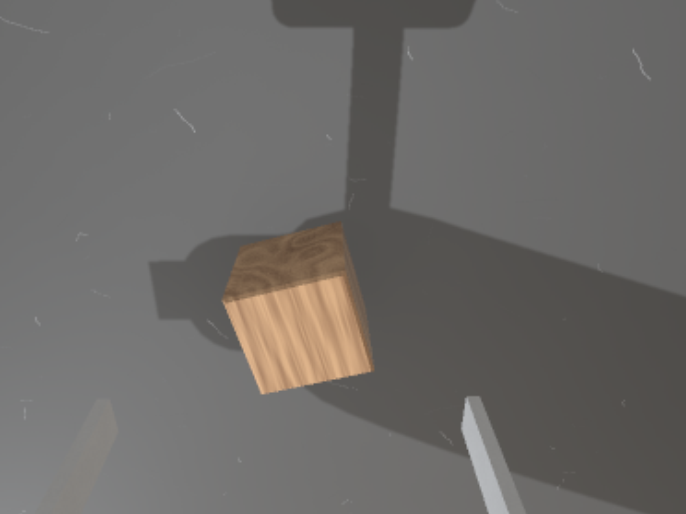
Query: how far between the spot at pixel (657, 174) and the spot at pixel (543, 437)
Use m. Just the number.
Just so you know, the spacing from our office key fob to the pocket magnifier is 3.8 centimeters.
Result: 0.137
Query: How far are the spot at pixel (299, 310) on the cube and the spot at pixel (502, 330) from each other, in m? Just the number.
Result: 0.104
